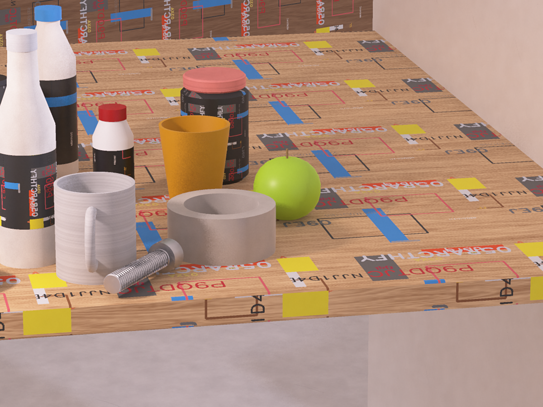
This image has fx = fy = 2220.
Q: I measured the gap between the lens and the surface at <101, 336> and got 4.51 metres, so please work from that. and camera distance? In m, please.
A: 4.51 metres
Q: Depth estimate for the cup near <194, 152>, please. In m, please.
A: roughly 2.35 metres
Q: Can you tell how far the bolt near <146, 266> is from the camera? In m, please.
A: roughly 2.13 metres
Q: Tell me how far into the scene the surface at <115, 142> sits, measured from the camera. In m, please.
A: roughly 2.37 metres
